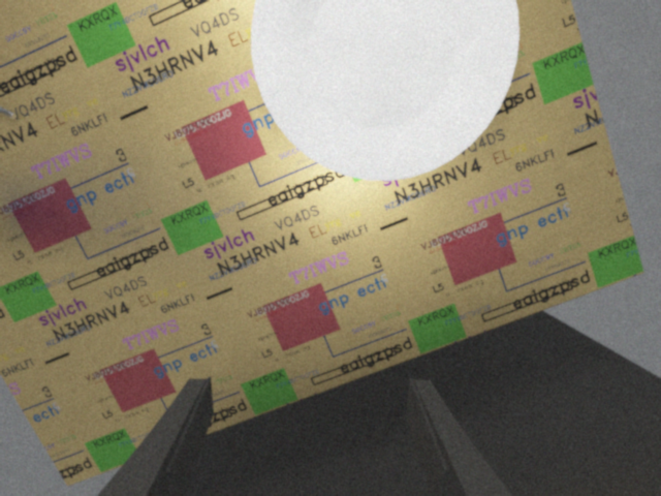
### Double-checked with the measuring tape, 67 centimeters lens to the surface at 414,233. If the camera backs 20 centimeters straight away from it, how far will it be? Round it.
87 centimeters.

